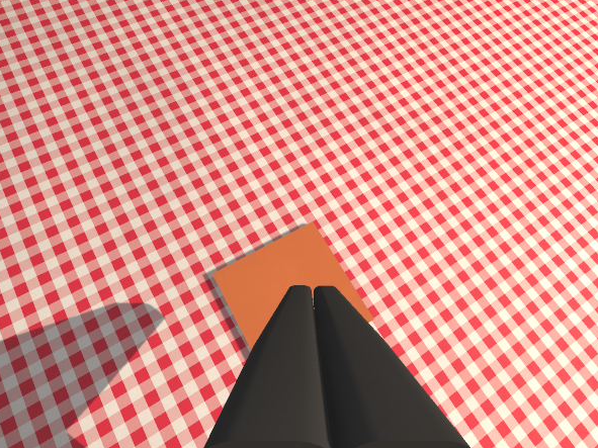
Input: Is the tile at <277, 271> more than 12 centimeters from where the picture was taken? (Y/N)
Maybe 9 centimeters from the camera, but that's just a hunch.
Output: Y
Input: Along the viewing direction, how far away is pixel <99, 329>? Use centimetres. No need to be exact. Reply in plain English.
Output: Its depth is about 13 centimeters.
